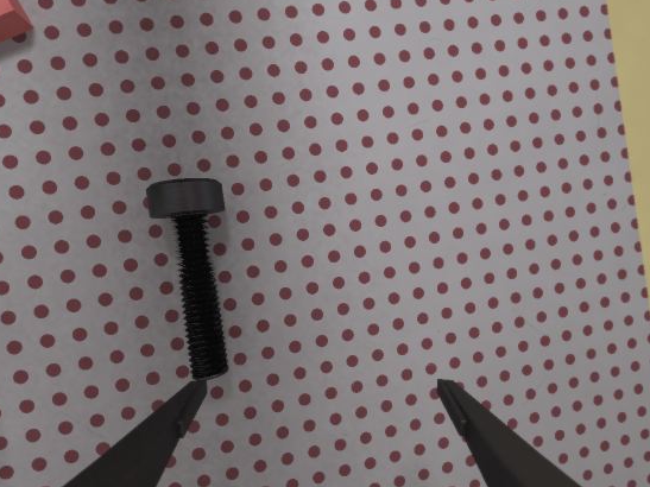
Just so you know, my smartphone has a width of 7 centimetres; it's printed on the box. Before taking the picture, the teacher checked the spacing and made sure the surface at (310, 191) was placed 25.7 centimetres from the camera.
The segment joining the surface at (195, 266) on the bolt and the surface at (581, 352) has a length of 28.9 centimetres.
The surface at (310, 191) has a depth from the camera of 25.7 centimetres.
